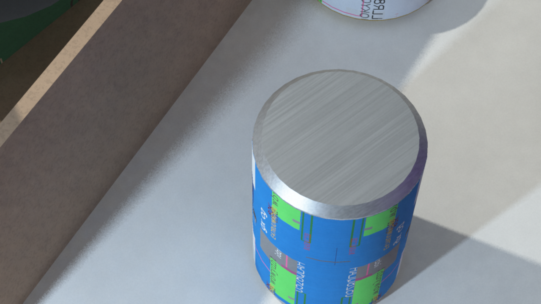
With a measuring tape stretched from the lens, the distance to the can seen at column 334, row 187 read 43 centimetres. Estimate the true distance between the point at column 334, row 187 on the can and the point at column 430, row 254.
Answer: roughly 11.3 centimetres
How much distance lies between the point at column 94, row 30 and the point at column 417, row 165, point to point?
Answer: roughly 13.6 centimetres
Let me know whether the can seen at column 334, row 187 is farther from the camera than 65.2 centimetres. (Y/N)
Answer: N
